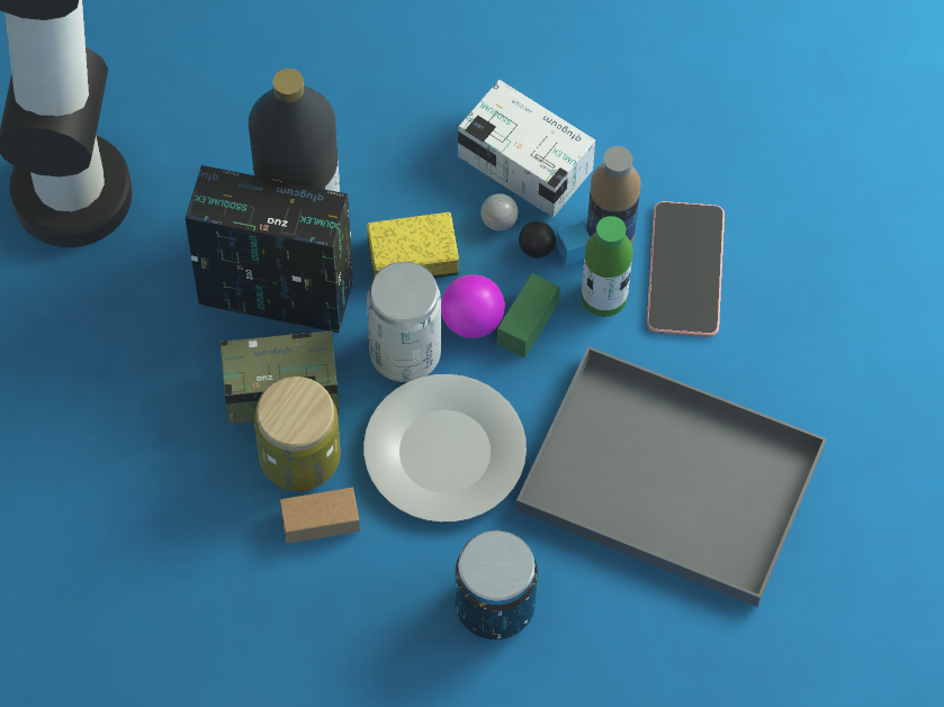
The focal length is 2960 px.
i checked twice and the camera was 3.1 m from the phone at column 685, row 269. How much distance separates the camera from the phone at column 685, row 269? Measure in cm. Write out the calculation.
Depth ≈ 310.0 cm (from the question)
There's nothing to calculate: the depth is 310.0 cm.
